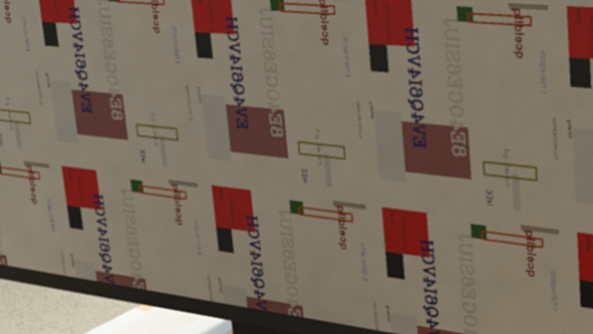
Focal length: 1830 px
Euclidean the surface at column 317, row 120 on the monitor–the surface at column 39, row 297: 269.3 centimetres
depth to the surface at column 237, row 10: 106.6 centimetres
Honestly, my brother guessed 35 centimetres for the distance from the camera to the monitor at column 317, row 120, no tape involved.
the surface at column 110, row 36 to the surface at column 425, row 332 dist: 26.8 centimetres
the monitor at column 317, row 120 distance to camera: 105.5 centimetres
